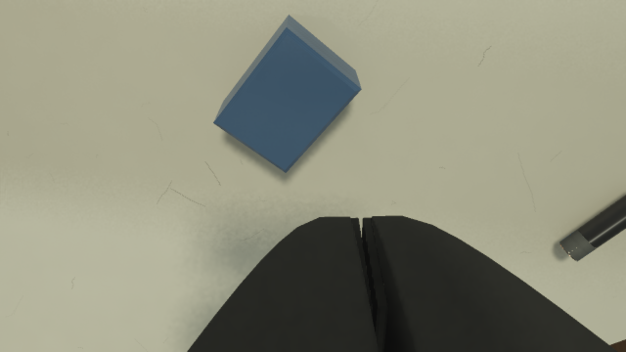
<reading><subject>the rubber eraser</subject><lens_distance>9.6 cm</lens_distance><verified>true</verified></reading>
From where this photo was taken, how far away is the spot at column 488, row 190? Depth: 18.4 cm.
